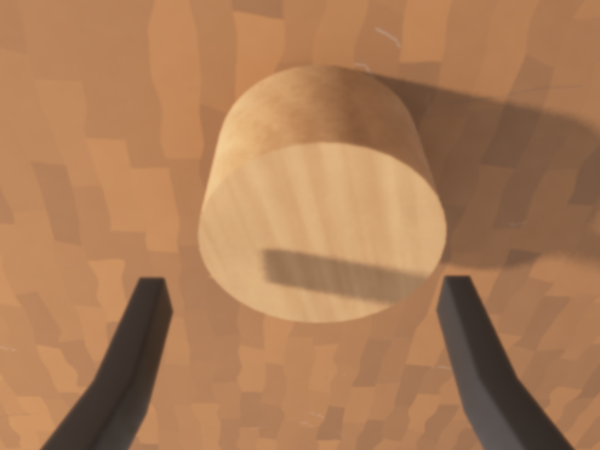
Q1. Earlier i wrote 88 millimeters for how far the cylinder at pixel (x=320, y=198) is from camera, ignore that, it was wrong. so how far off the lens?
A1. 117 millimeters.

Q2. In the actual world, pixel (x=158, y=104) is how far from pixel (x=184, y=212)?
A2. 41 millimeters.

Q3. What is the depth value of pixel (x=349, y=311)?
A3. 145 millimeters.

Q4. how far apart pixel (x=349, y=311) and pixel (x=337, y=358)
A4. 92 millimeters.

